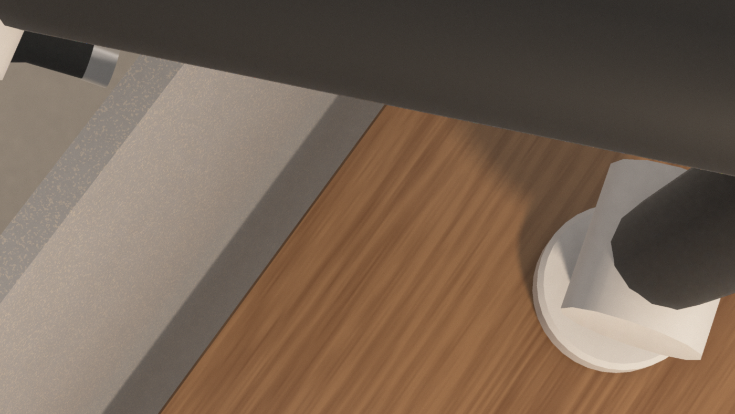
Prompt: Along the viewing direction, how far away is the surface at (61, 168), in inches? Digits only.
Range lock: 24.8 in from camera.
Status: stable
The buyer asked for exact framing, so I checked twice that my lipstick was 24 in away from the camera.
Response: 24.8

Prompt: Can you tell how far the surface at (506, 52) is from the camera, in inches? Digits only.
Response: 17.9

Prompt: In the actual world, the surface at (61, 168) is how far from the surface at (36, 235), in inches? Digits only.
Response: 1.3

